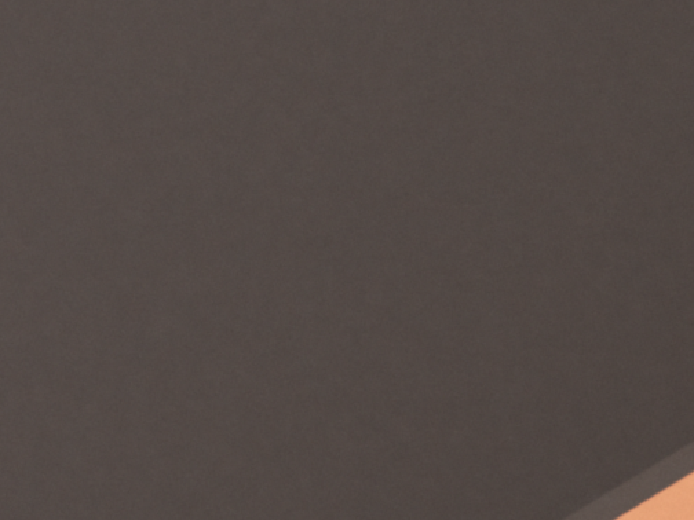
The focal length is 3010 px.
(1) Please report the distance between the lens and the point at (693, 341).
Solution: Its depth is about 797 millimeters.
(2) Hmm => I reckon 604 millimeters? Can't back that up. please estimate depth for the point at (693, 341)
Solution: Estimated at 797 millimeters.
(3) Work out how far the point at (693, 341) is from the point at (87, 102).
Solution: Around 246 millimeters, point to point.
